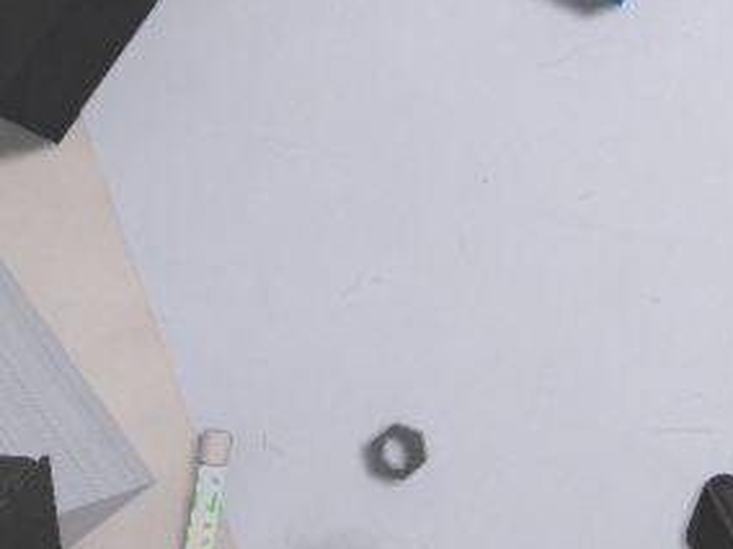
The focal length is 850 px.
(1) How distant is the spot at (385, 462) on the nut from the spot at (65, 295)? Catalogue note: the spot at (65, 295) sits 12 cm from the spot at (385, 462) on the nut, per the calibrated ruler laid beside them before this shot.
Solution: 12 cm
